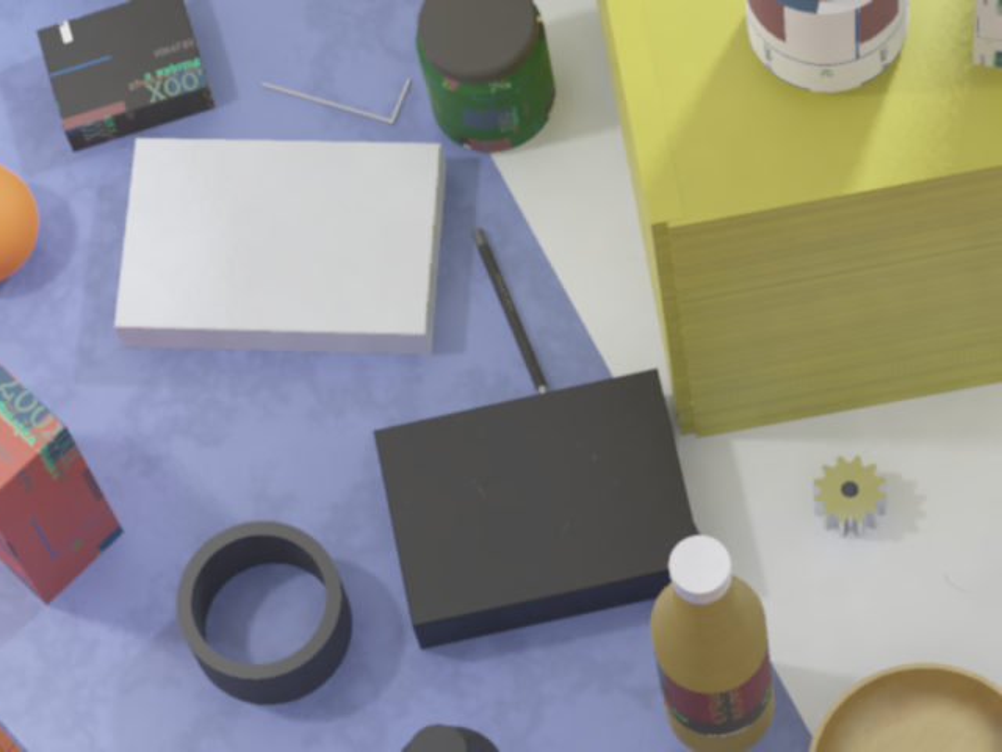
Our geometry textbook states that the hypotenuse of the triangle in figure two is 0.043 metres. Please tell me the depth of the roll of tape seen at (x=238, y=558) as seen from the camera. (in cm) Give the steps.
Actual size ~ 9.1 cm
Endpoints: (192, 649), (339, 576)
Apparent size = sqrt((339 - 192)**2 + (649 - 576)**2) = 164 px
Focal length ~ 3770 px
Distance from the camera = focal length * actual size / apparent size = 3770 * 9.1 / 164 = 209.2 cm
